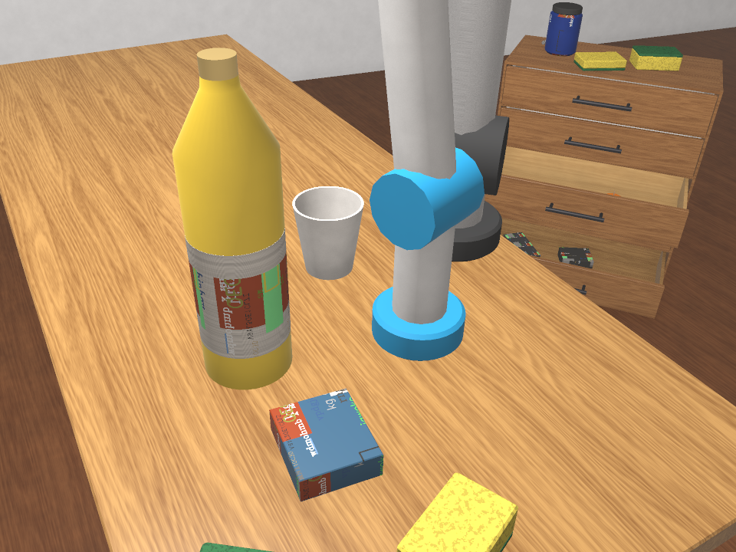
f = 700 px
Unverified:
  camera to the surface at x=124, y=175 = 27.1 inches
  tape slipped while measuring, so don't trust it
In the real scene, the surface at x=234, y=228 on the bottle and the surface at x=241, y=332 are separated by 4.3 inches, point to point.
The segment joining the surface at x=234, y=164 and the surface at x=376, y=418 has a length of 10.5 inches.
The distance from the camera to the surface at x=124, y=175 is 41 inches.
